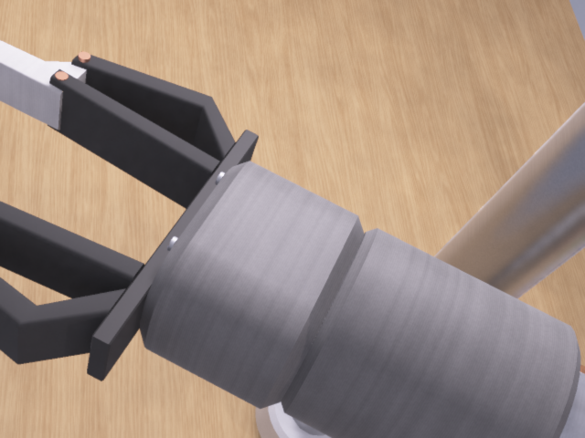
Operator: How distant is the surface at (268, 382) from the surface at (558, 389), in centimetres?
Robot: 8.5 centimeters
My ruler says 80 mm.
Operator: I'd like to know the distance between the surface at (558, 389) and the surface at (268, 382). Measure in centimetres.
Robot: 8 centimeters
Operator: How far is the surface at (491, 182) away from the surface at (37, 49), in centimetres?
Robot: 47 centimeters
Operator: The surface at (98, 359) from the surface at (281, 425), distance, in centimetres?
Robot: 35.7 centimeters
